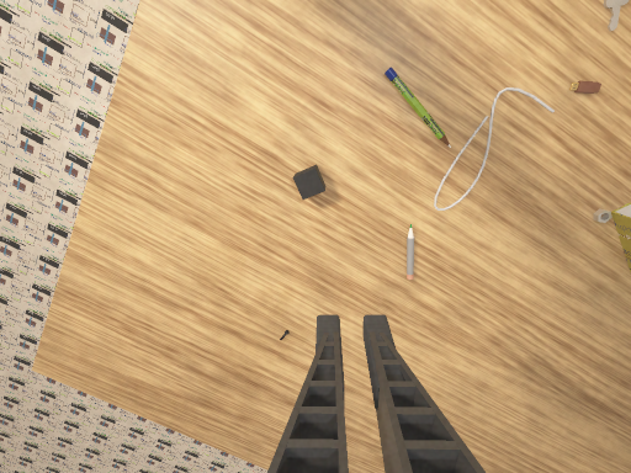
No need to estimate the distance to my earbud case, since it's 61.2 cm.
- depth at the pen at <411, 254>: 43.2 cm
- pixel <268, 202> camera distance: 42.4 cm
